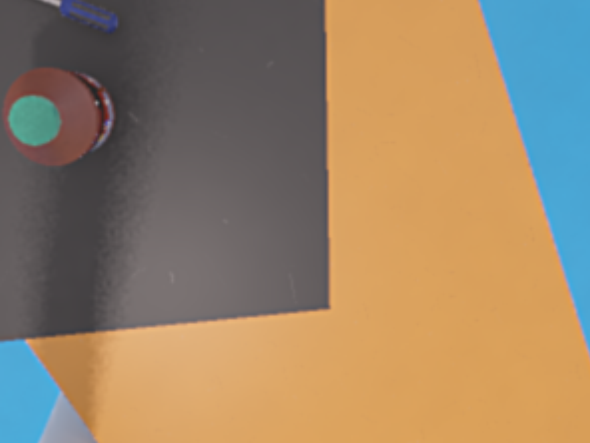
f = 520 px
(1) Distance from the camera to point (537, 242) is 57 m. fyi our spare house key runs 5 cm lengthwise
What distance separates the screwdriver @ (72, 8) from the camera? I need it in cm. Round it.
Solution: 42 cm
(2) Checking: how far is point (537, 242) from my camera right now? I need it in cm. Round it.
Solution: Roughly 57 cm. The 57 m figure must have the wrong number or unit.
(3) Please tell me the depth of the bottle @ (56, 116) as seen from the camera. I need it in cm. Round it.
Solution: 32 cm
